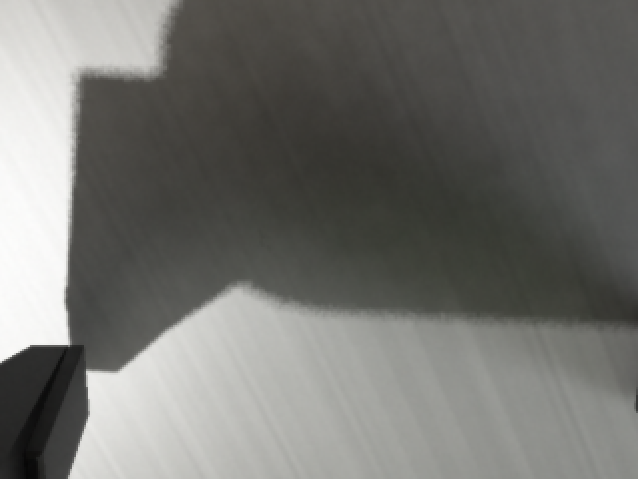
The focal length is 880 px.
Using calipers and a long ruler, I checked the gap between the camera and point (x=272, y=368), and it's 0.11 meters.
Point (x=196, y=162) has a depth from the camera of 0.099 meters.
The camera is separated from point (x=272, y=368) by 0.11 meters.
